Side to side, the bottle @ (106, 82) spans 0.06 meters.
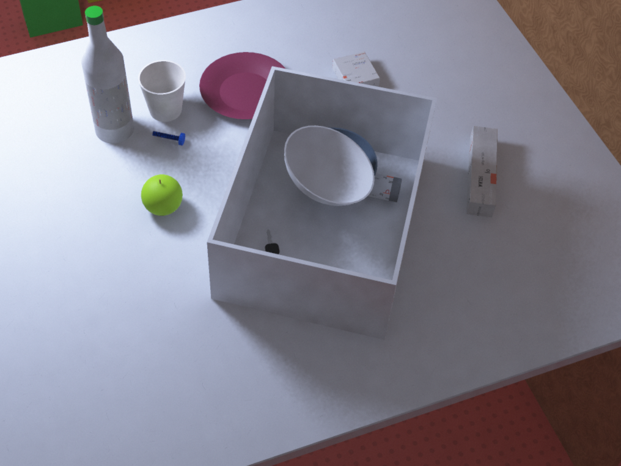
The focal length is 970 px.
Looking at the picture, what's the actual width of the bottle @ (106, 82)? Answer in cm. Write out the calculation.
Real size ≈ 6.0 cm (given)
No estimate is needed, so the answer is 6.0 cm.
